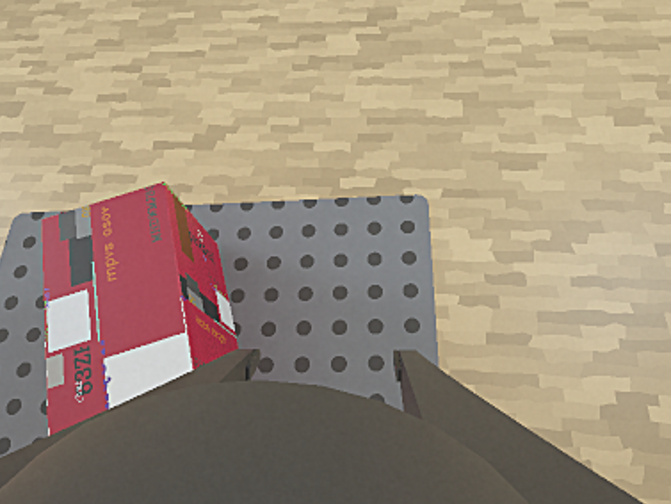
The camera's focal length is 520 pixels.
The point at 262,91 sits 44.4 cm from the camera.
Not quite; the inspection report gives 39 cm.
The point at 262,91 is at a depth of 39 cm.
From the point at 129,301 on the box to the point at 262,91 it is 21 cm.
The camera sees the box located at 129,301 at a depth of 24.3 cm.
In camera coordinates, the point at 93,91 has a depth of 41.3 cm.
